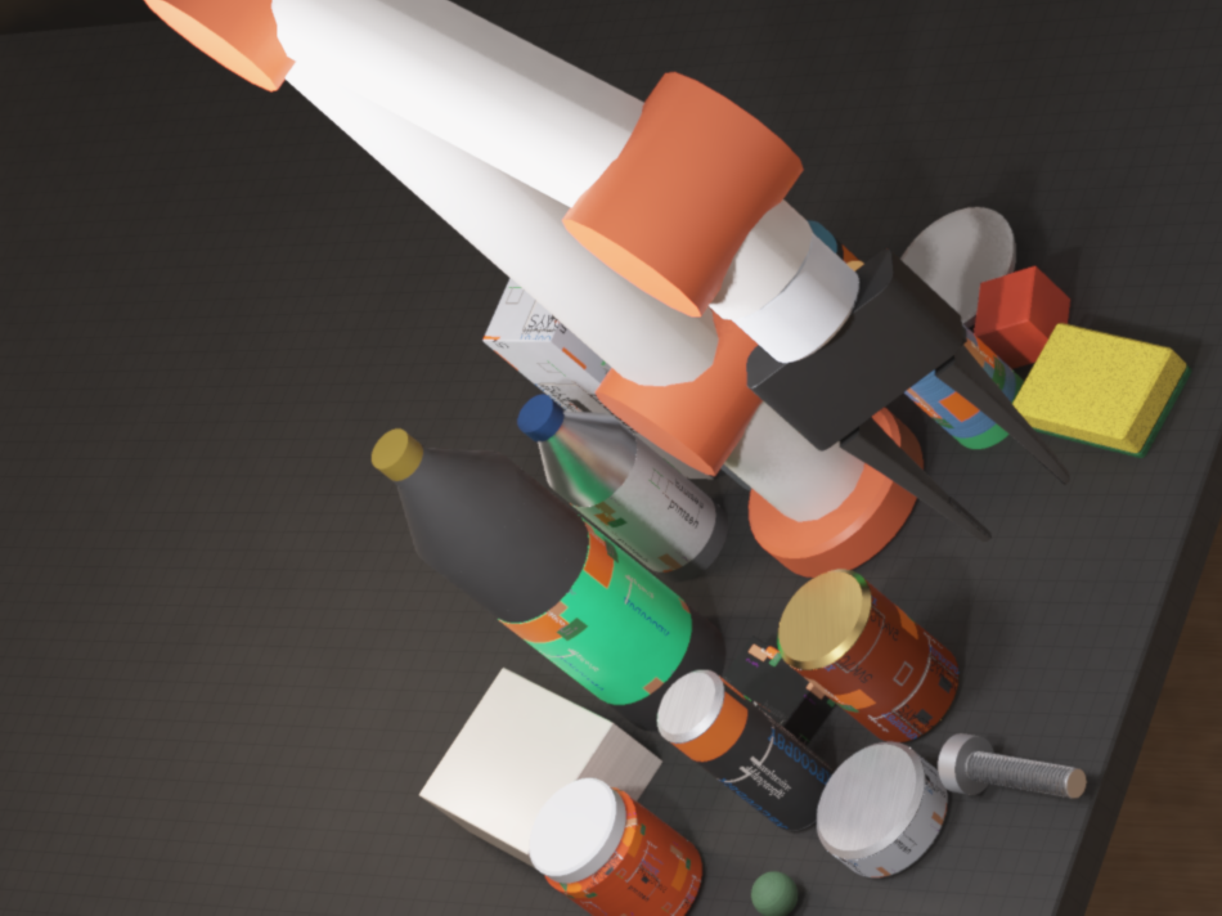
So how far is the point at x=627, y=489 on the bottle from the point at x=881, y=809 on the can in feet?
1.1 feet
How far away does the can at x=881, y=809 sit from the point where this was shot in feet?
10.8 feet
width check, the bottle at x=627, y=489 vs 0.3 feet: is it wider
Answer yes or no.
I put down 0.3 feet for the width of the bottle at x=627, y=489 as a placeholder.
No
